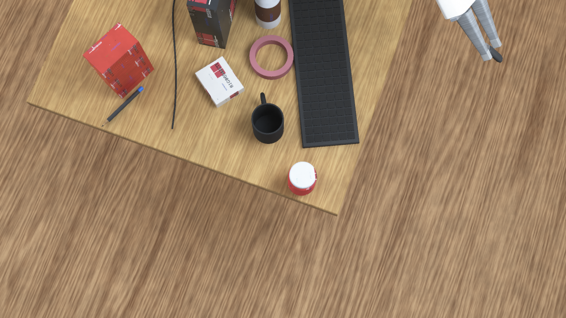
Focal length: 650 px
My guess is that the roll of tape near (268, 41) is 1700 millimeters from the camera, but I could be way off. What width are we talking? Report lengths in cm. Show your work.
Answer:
Distance: about 151.9 cm
Opposite edges: (249, 57), (293, 57)
Size in the image = 293 - 249 = 44 px
Real size = distance * size in the image / focal length = 151.9 * 44 / 650 = 10.3 cm
